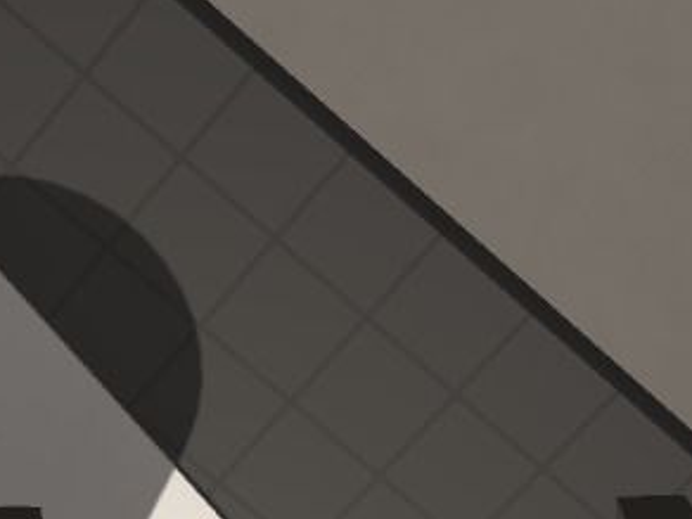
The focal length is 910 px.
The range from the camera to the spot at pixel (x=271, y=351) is 0.247 meters.
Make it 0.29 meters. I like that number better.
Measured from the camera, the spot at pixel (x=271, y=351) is 0.247 meters away.
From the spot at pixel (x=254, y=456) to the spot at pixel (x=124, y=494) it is 0.038 meters.
